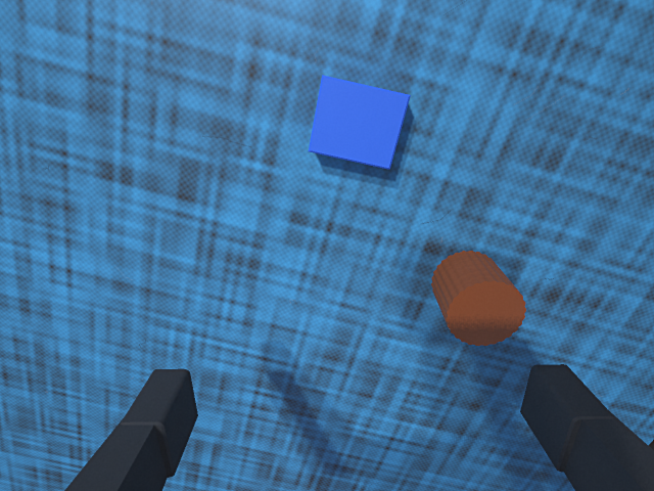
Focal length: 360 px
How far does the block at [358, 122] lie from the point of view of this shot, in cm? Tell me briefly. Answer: About 11.5cm.
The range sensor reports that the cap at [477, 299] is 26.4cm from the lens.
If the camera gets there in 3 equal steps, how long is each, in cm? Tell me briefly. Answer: It works out to 8.8cm.
